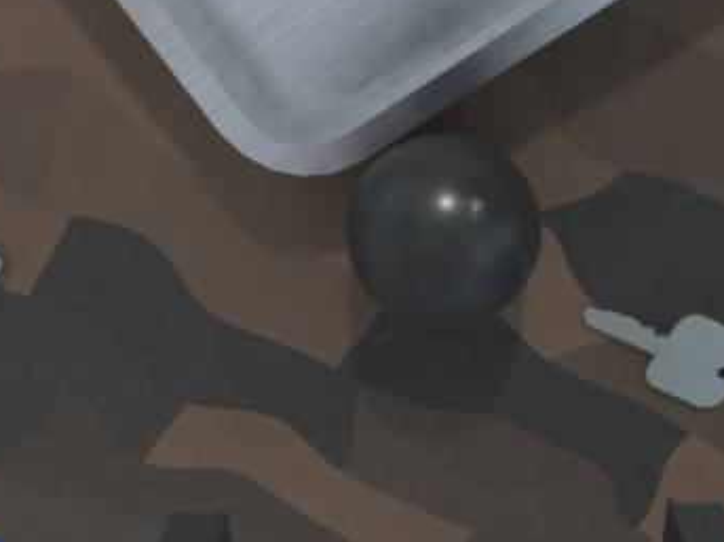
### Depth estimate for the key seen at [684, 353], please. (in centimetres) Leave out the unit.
24.5

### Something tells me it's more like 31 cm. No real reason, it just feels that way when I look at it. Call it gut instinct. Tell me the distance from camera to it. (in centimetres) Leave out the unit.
24.5

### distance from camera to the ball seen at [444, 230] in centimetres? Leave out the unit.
18.8

